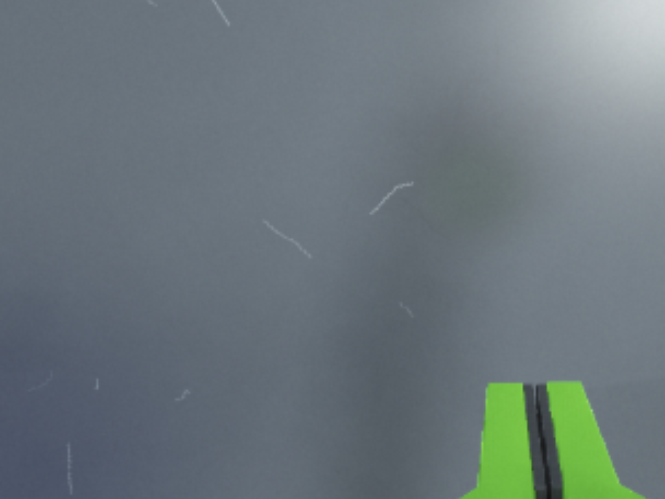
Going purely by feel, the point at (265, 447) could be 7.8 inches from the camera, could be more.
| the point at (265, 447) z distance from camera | 9.5 inches. |
